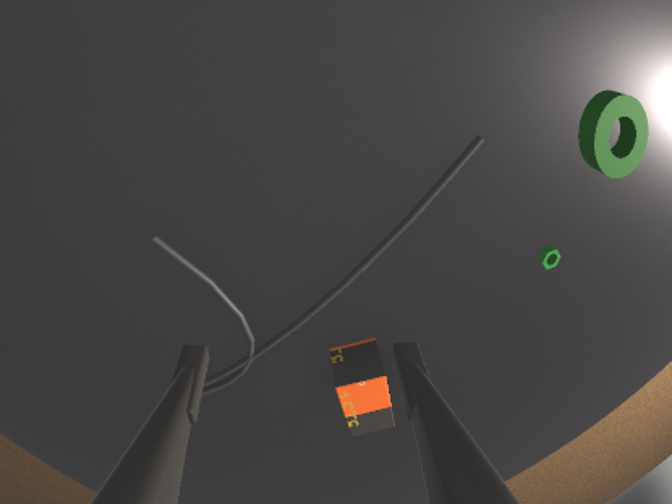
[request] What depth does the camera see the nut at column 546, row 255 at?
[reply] 11.3in
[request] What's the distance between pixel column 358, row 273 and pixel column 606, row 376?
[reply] 14.9in
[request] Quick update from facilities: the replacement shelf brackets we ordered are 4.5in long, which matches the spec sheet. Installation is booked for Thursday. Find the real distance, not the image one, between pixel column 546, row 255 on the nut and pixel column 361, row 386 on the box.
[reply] 6.9in
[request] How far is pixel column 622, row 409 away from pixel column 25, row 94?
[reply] 107.7in
